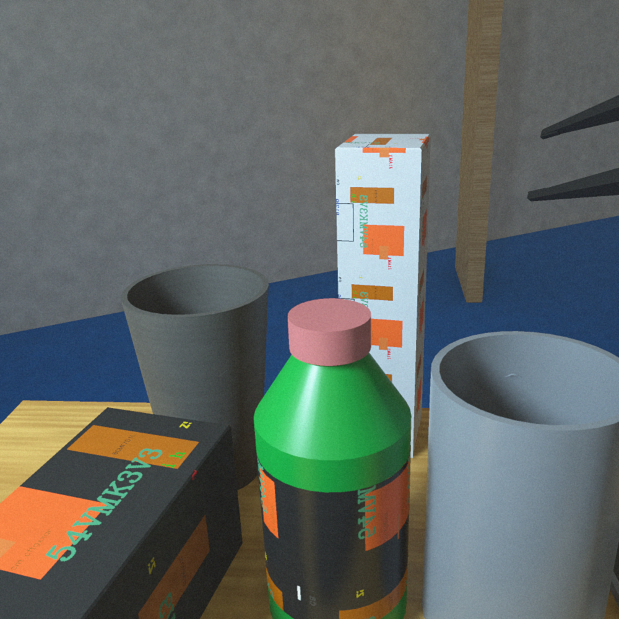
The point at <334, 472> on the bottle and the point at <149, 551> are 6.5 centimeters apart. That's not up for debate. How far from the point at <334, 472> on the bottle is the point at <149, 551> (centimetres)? 6.5
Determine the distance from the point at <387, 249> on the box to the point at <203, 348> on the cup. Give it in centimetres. 9.4
